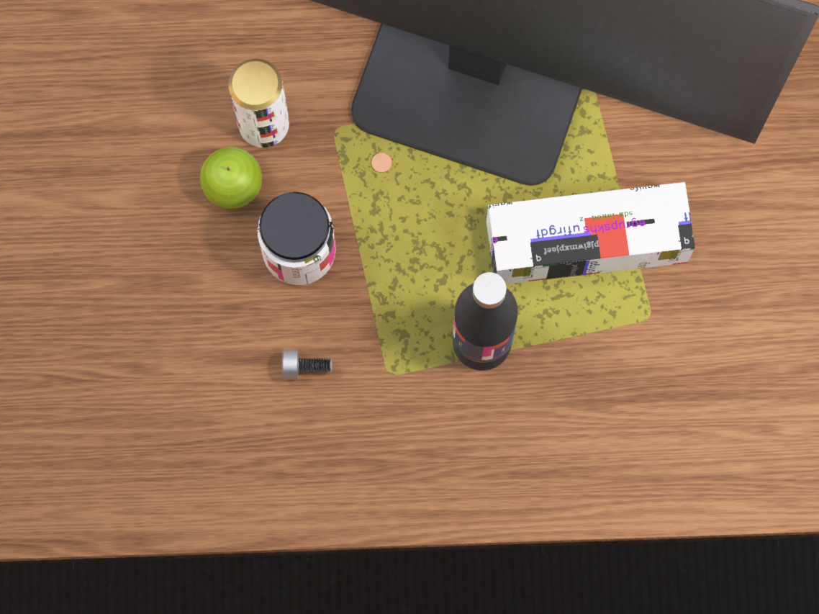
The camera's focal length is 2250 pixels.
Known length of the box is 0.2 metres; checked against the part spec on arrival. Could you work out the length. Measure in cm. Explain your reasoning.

Actual span ≈ 20.0 cm, as given
No estimate is needed, so the answer is 20.0 cm.
